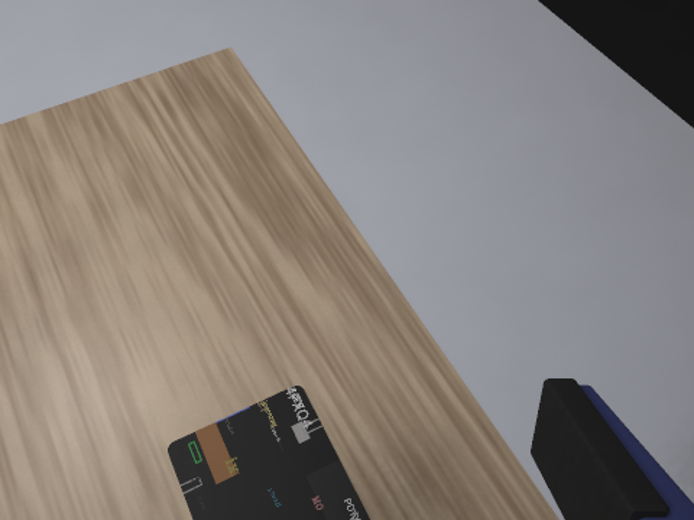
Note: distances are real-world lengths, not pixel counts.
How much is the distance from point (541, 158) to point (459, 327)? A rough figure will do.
10cm
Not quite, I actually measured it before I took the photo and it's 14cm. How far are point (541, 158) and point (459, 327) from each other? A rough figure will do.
14cm
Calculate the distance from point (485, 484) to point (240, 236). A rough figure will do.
19cm
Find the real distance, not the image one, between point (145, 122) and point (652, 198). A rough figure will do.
33cm
